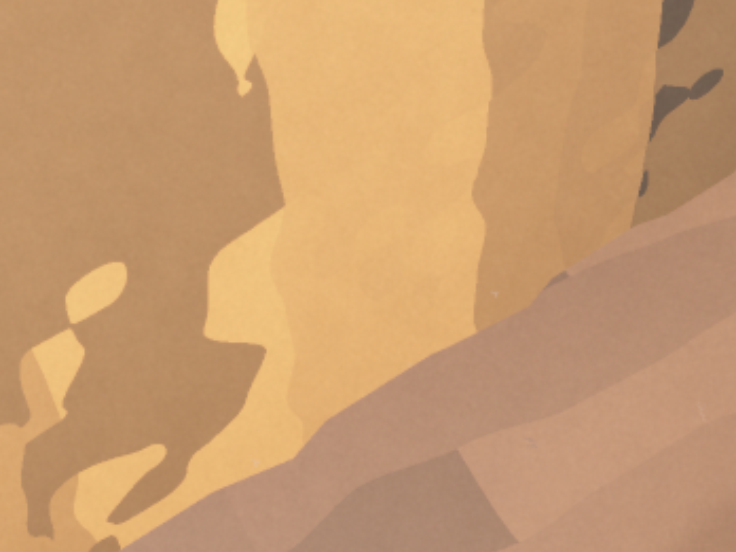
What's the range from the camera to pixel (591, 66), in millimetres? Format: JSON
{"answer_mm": 246}
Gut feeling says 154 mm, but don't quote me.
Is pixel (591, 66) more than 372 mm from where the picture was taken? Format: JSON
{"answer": false}
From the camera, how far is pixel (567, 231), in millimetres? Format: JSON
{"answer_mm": 279}
